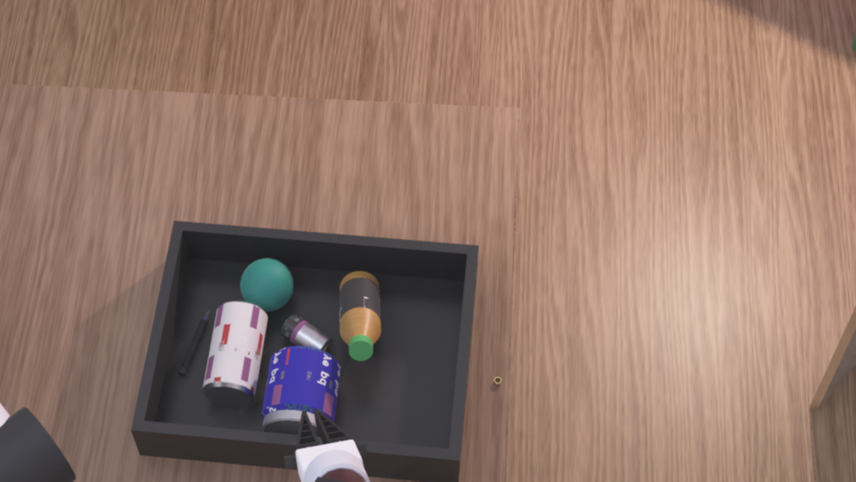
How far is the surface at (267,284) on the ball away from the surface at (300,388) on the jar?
17 cm or so.
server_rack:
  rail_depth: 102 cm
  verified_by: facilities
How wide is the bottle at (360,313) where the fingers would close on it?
I'd say 5 cm.
